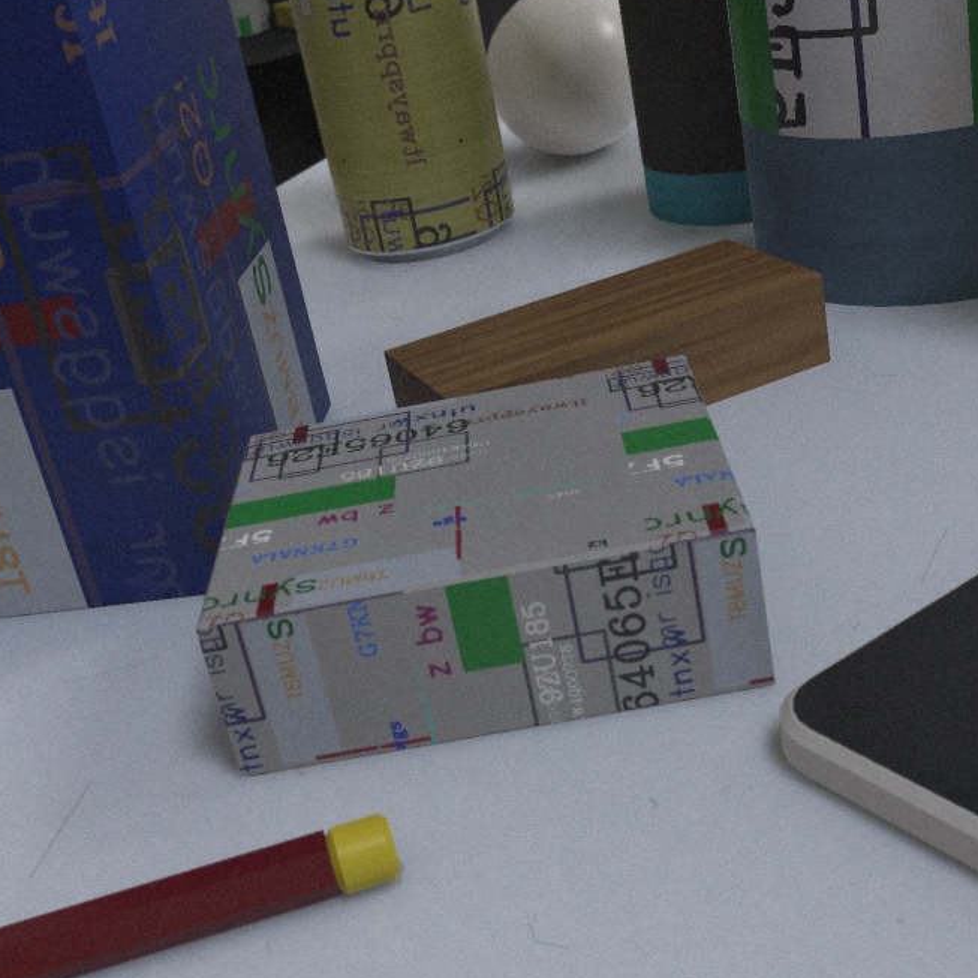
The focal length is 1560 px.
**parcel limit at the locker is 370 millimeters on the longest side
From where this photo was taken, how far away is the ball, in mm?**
506

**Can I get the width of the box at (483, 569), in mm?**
82

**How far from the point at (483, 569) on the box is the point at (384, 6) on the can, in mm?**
252

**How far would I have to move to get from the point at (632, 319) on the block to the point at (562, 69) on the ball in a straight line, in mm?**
205

